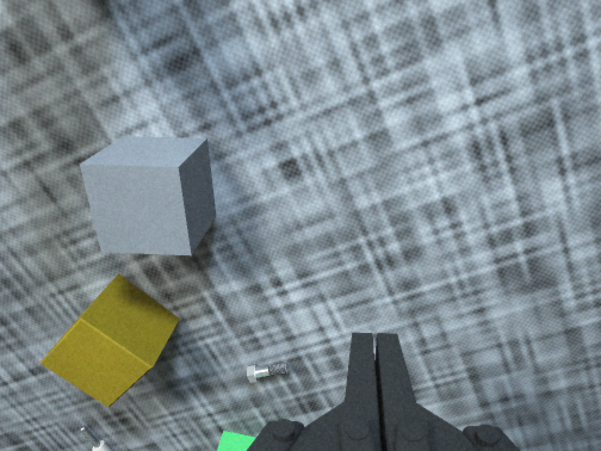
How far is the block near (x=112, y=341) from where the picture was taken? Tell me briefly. Looks like 232 millimetres.
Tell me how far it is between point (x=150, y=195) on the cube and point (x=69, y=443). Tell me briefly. Roughly 228 millimetres.
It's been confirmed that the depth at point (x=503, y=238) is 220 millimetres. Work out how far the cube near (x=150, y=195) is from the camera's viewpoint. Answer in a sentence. It's 190 millimetres away.
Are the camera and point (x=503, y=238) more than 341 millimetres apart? no
